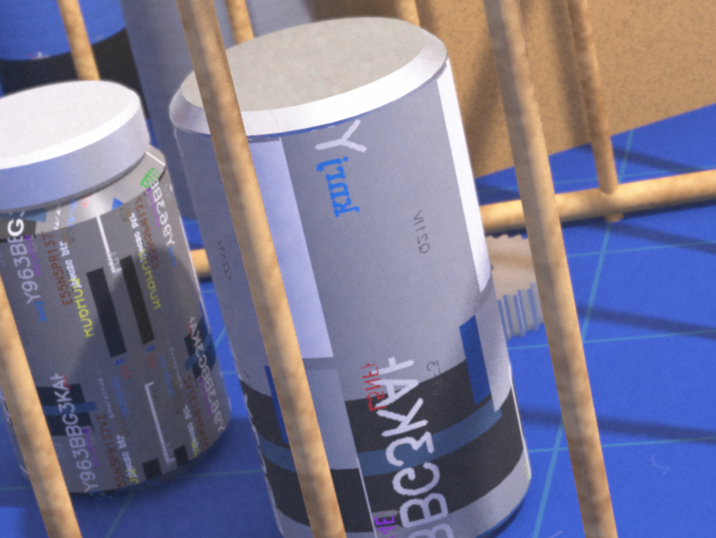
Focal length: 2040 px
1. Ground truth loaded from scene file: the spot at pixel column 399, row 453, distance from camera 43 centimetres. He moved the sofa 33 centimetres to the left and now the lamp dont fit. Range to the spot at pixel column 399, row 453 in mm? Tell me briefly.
The answer is 430 mm.
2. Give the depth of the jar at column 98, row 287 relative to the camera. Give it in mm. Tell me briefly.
475 mm.
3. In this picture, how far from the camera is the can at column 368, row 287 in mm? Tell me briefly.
That's 414 mm.
